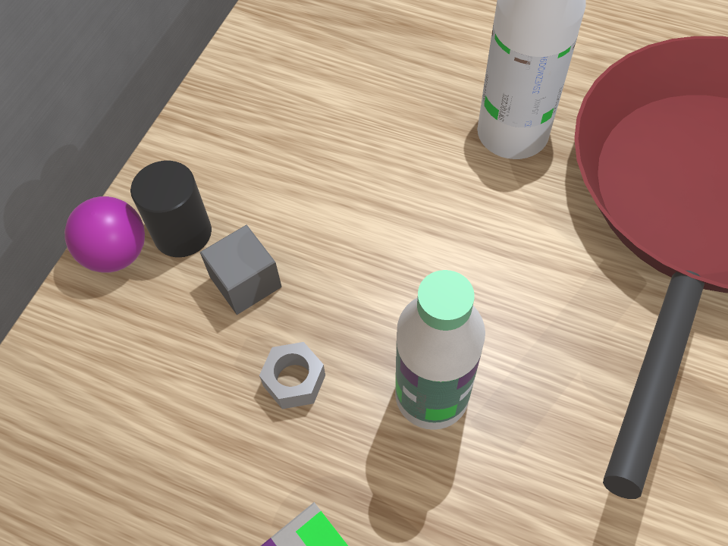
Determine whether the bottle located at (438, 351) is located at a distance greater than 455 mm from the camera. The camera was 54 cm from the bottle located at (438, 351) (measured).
yep
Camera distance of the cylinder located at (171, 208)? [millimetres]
roughly 686 mm
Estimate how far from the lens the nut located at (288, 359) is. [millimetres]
roughly 683 mm
